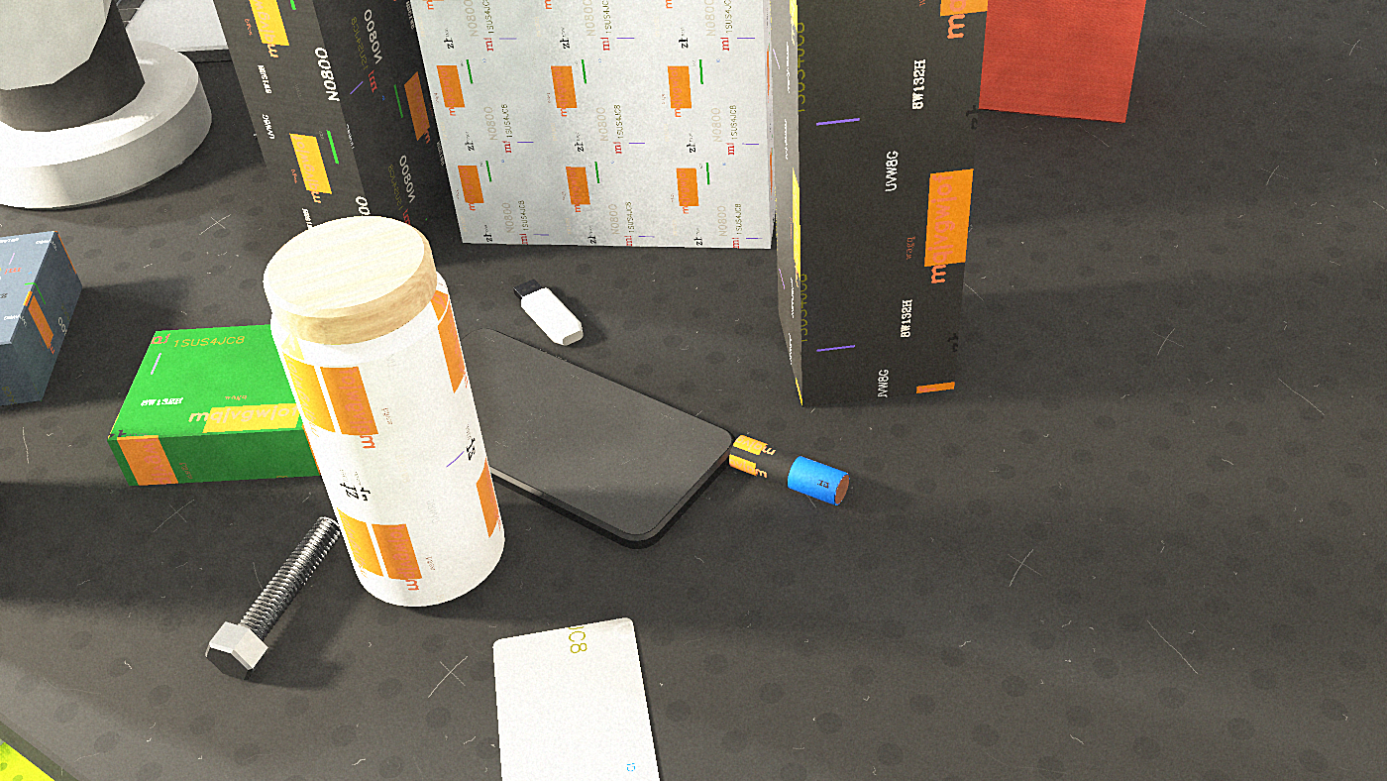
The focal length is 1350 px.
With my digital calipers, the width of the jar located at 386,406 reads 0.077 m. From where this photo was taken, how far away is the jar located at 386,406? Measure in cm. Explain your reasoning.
True span ~ 7.7 cm, as given
Edges: (308, 437), (469, 384)
Apparent span = sqrt((469 - 308)**2 + (437 - 384)**2) = 169 px
Distance from the camera = focal length * true span / apparent span = 1350 * 7.7 / 169 = 61.5 cm
